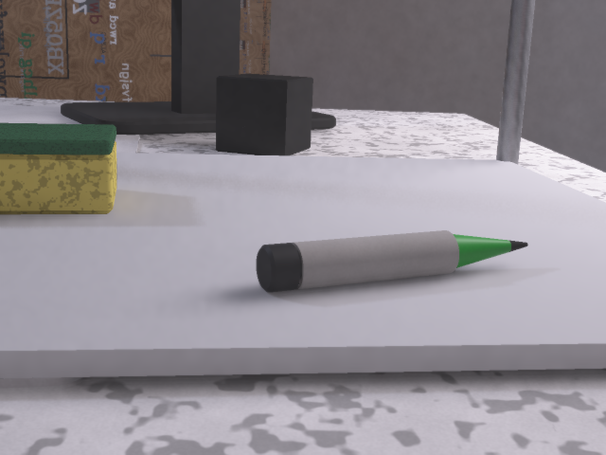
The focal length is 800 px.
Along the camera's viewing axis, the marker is 245 mm out.
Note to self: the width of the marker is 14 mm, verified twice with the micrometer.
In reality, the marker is 14 mm wide.
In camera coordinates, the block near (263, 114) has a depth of 561 mm.
